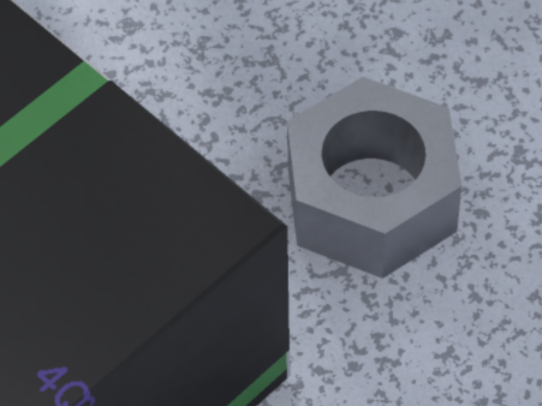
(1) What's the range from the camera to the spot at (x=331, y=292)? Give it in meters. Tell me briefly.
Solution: 0.443 meters, roughly.
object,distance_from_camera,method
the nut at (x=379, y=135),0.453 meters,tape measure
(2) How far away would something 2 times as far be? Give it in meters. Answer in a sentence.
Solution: That would be 0.906 meters.
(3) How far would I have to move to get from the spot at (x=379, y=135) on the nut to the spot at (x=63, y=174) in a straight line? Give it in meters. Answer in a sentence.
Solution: I get 0.084 meters.
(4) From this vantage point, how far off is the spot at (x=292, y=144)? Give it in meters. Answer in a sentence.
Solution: It's 0.442 meters away.
